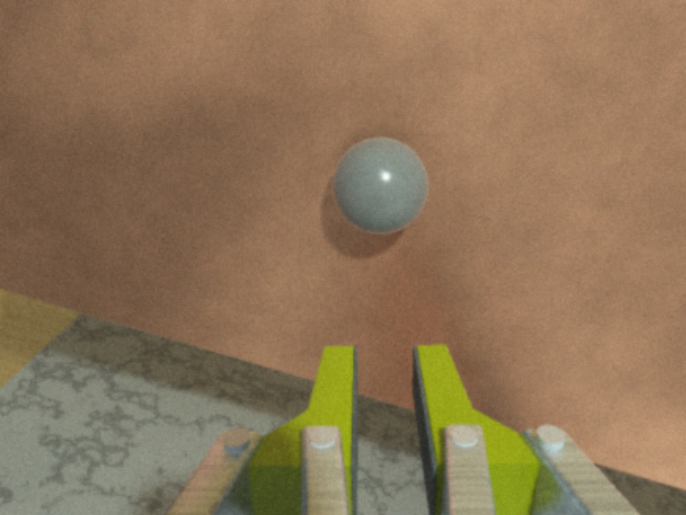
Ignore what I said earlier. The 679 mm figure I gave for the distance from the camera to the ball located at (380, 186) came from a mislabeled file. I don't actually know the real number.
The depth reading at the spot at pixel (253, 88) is 383 mm.
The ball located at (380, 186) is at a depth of 338 mm.
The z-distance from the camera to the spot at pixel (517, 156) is 392 mm.
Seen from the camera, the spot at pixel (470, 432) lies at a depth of 95 mm.
